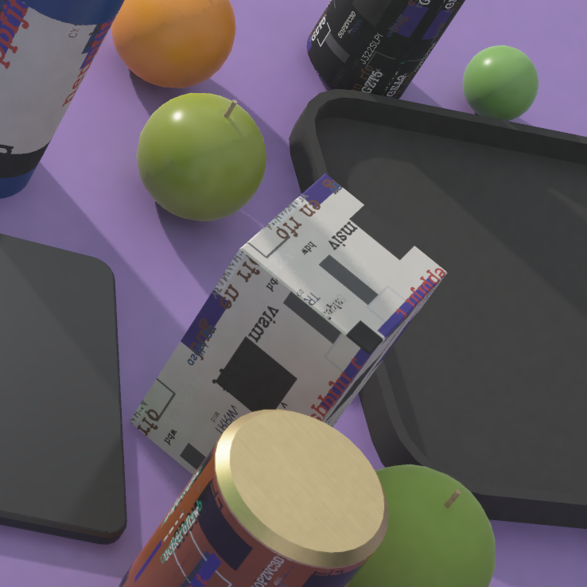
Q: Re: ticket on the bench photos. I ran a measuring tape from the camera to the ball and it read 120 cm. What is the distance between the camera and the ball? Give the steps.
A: Distance from the camera ≈ 120.0 cm (your figure)
There's nothing to calculate: the depth is 120.0 cm.
